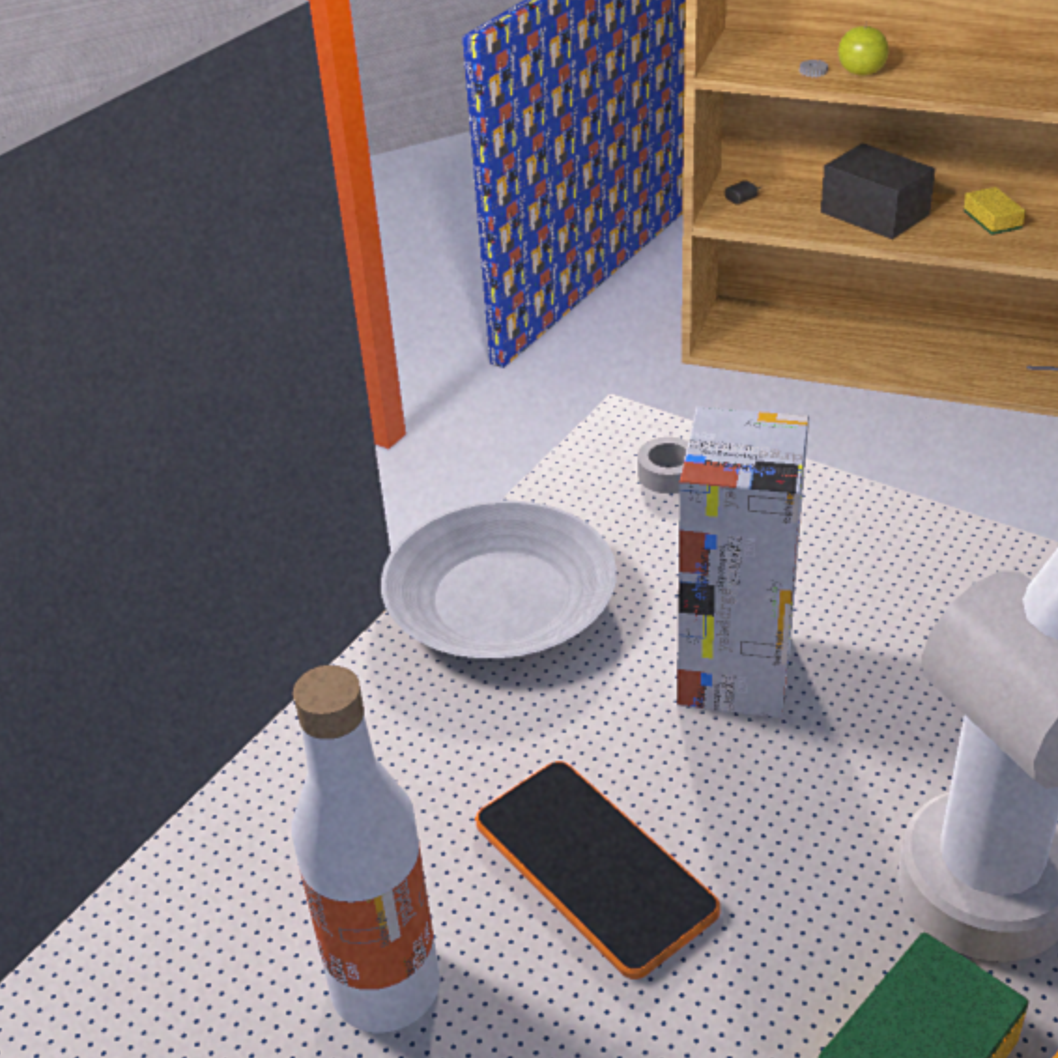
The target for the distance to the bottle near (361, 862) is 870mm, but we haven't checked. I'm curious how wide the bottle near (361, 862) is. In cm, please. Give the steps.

Distance ≈ 70.8 cm
Endpoints: (297, 858), (417, 838)
Size in the image = √((417 − 297)² + (858 − 838)²) = 122 px
Focal length ≈ 1470 px
True size = distance × size in the image ÷ focal length = 70.8 × 122 ÷ 1470 = 5.9 cm
